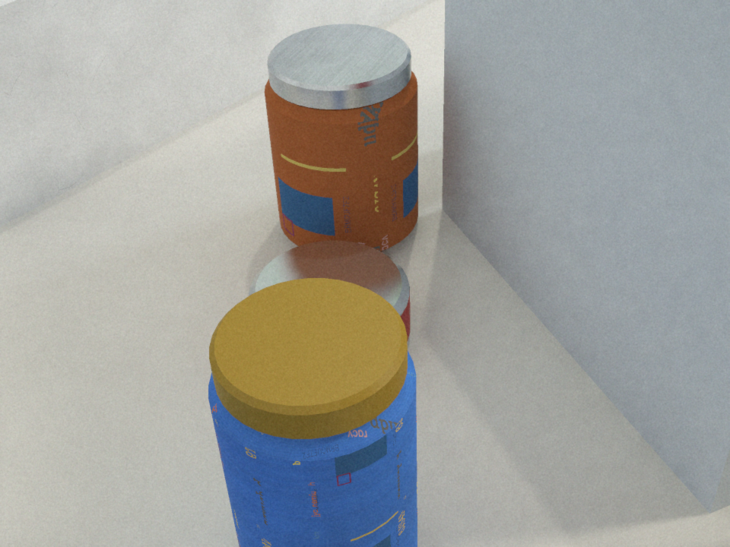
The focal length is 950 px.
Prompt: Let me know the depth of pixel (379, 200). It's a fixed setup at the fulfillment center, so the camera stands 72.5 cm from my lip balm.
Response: Roughly 54 cm.

